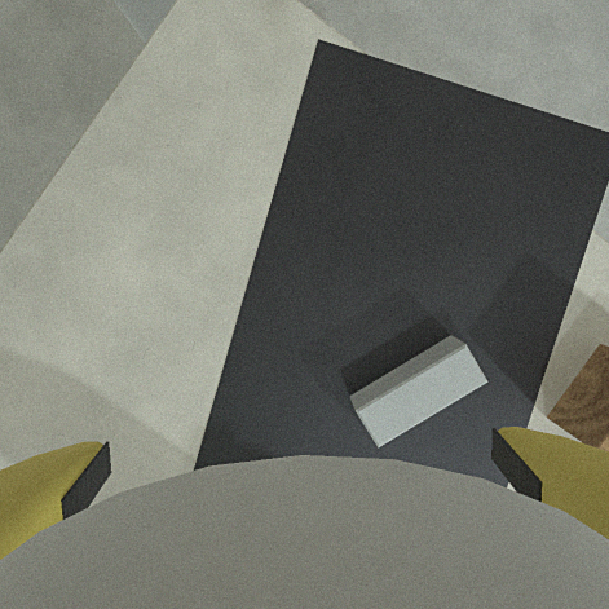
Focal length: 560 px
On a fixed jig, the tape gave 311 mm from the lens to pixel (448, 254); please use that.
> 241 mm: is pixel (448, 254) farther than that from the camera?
yes
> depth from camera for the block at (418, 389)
291 mm
